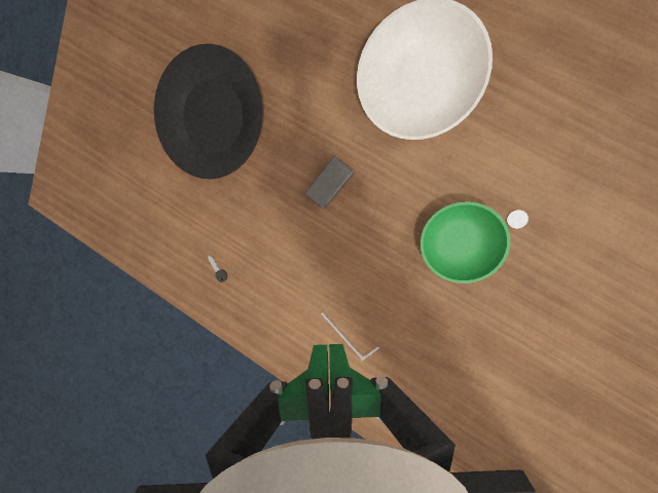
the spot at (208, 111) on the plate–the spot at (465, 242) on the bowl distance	36 cm
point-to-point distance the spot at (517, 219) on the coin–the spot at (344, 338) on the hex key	25 cm
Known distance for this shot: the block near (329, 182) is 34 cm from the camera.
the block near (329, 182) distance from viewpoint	34 cm
